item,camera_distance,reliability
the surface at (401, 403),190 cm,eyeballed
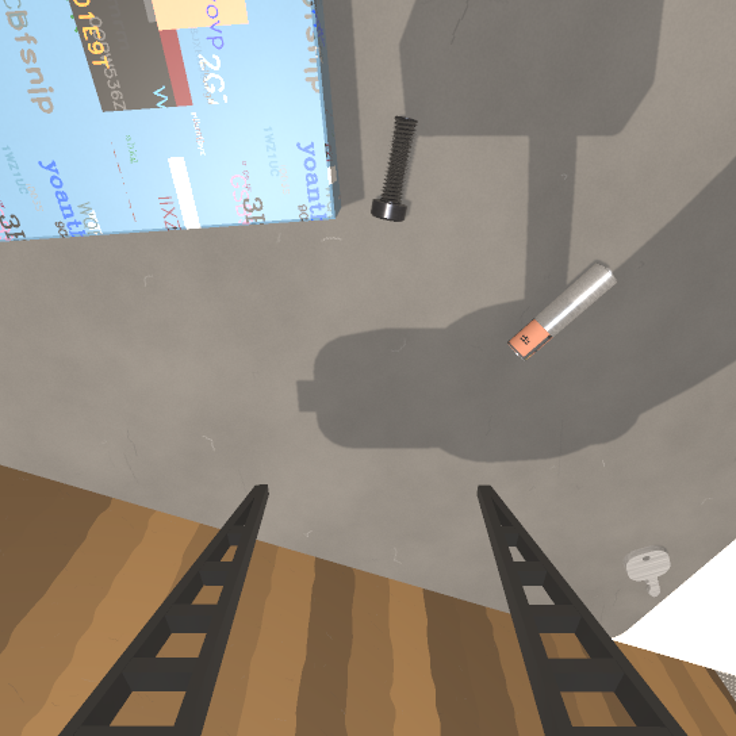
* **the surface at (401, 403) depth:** 18.8 cm
